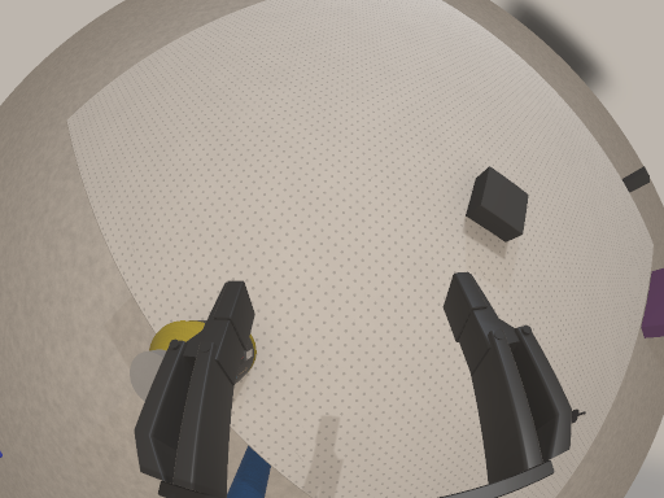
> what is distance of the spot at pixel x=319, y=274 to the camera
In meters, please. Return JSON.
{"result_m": 0.293}
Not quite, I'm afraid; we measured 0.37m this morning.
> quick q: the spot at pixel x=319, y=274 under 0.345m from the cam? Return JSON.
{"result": false}
